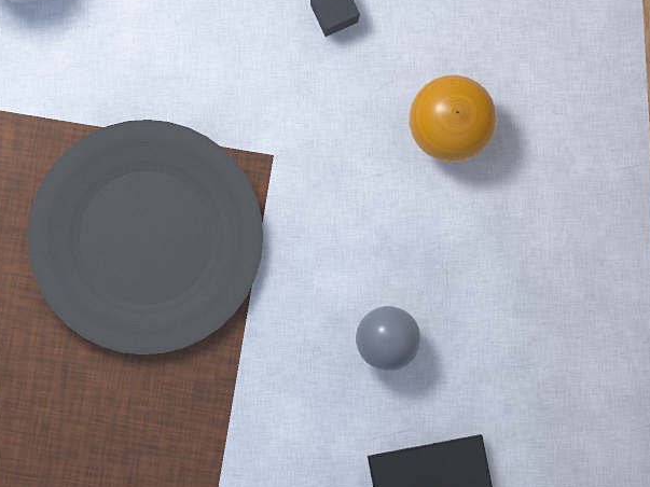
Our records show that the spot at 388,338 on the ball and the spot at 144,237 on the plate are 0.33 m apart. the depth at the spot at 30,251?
That's 1.86 m.
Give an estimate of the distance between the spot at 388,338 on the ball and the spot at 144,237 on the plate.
0.33 m
